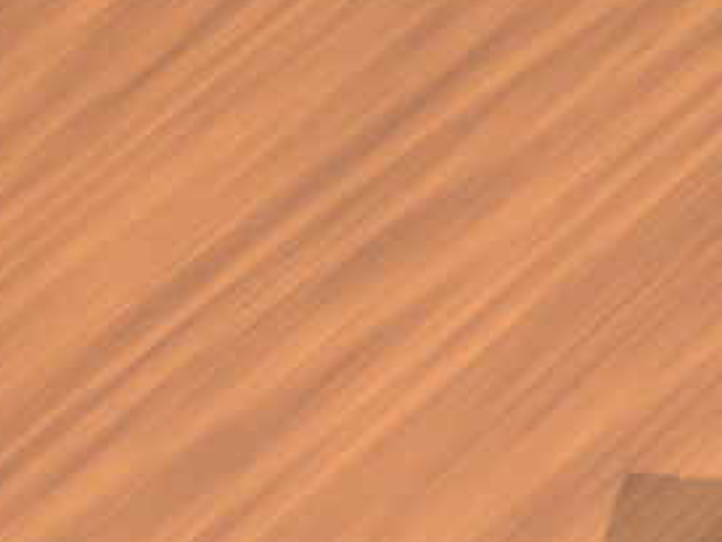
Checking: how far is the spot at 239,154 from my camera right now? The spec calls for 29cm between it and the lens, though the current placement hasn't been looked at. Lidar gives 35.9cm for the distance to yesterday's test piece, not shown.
Approx. 24.4cm
